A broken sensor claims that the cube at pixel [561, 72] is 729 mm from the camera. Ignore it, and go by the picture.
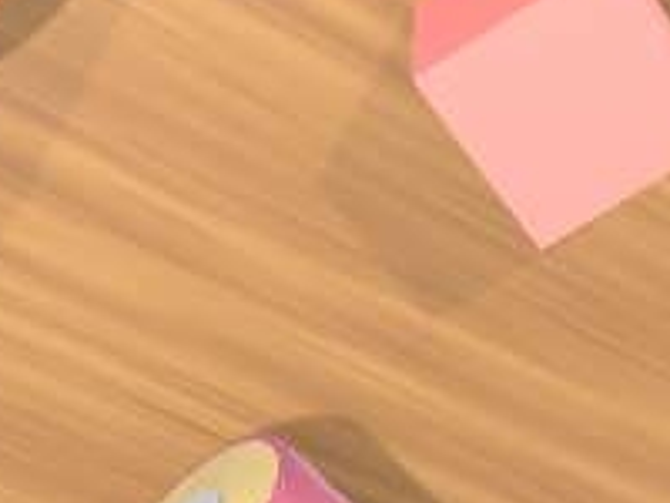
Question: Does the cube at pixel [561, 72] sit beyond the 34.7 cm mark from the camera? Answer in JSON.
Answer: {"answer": false}

